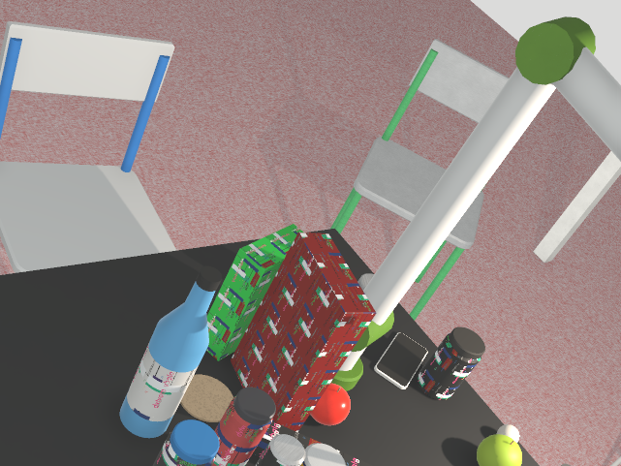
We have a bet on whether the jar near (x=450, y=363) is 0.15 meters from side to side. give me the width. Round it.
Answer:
Approx. 0.07 meters
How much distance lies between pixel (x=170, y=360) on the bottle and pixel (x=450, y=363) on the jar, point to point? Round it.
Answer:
Approx. 0.59 meters
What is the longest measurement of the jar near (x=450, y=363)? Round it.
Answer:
Approx. 0.14 meters
